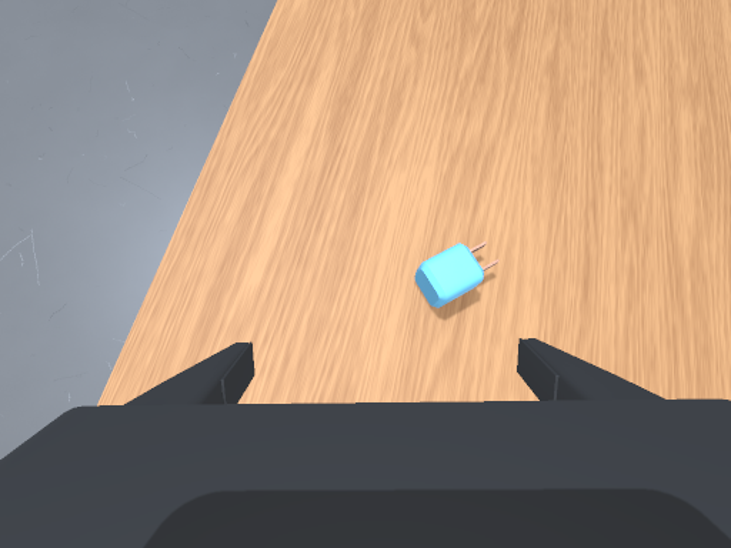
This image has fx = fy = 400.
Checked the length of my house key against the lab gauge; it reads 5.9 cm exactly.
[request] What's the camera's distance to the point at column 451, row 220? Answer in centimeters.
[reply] Roughly 25.7 cm
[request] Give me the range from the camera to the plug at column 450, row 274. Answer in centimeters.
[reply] Roughly 21.7 cm
